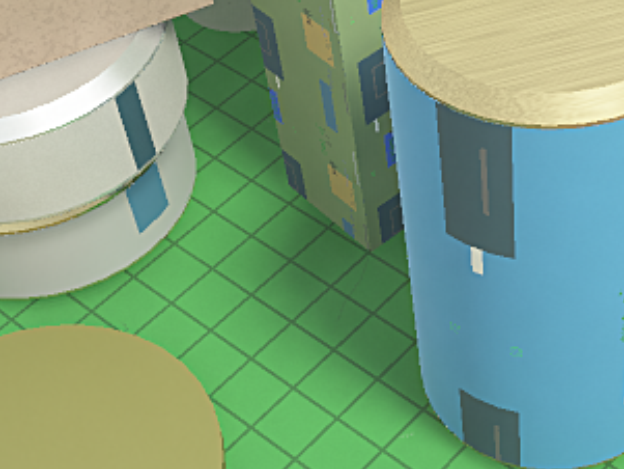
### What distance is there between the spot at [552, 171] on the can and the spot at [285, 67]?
About 12.7 cm.

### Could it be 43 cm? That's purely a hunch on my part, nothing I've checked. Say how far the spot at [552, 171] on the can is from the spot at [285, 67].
About 12.7 cm.

